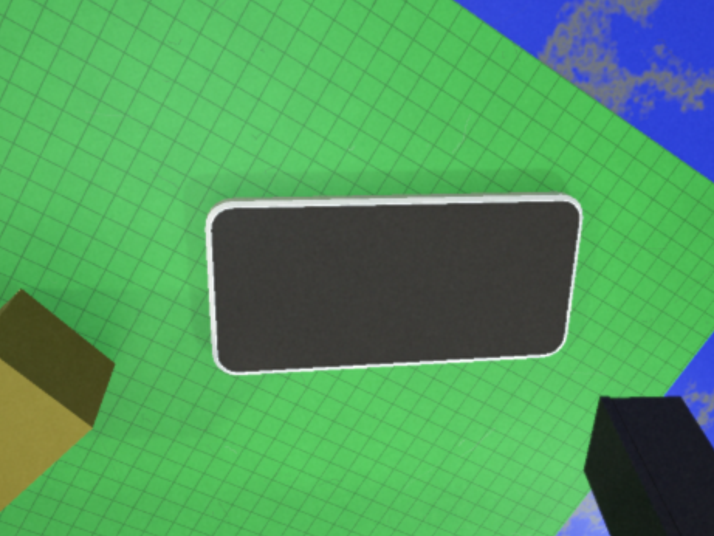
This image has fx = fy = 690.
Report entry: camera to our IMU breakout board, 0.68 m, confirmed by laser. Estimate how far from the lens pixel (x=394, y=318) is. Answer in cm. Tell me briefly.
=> Close to 27.2 centimeters.
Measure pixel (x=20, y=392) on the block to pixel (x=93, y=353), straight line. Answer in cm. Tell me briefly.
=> That's roughly 4.2 centimeters.
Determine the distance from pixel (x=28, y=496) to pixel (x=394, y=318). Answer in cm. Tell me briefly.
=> About 16.5 centimeters.
